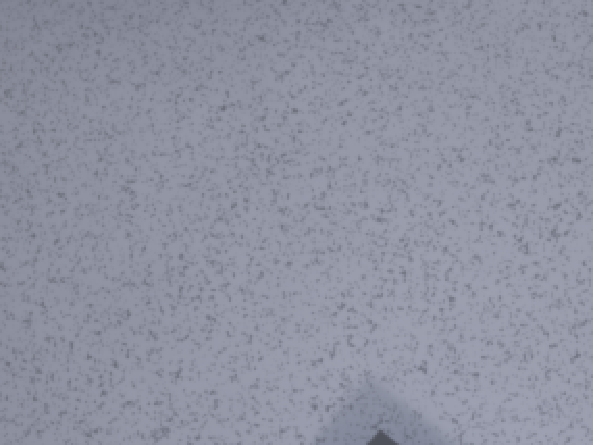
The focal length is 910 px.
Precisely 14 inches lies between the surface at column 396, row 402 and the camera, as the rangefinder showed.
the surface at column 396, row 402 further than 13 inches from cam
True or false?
True.
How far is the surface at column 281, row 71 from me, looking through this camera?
Approx. 16 inches.
